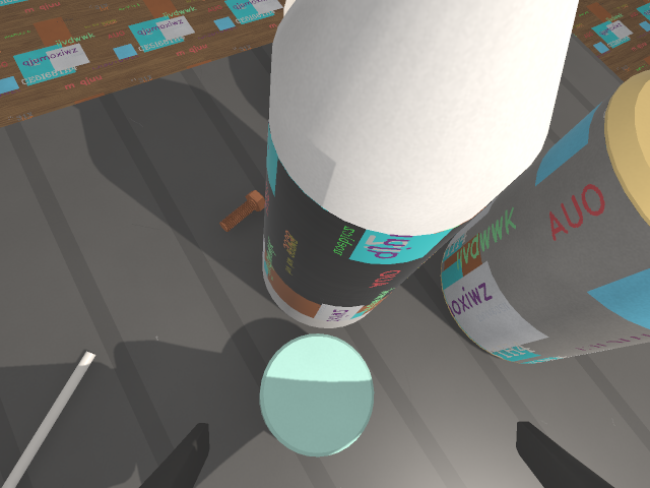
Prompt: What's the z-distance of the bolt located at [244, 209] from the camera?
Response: Around 18.7 centimeters

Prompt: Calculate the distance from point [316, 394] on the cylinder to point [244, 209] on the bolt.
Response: Around 9.1 centimeters

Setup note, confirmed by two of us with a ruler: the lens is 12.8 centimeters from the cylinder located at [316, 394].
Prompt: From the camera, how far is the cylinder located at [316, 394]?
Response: 12.8 centimeters

